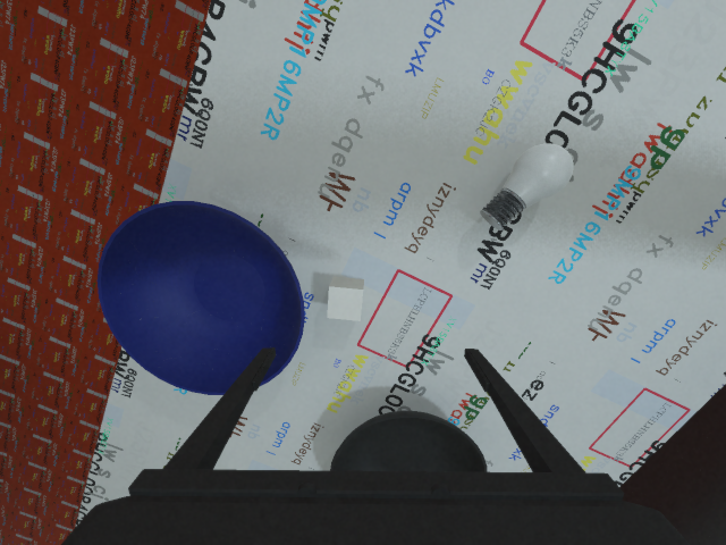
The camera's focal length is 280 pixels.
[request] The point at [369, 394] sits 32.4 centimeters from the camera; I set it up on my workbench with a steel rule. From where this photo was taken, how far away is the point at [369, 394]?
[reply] In camera coordinates, the point at [369, 394] has a depth of 32.4 centimeters.
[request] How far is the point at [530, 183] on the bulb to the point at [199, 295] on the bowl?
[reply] Measured in 3D, the distance from the point at [530, 183] on the bulb to the point at [199, 295] on the bowl is 32.7 centimeters.
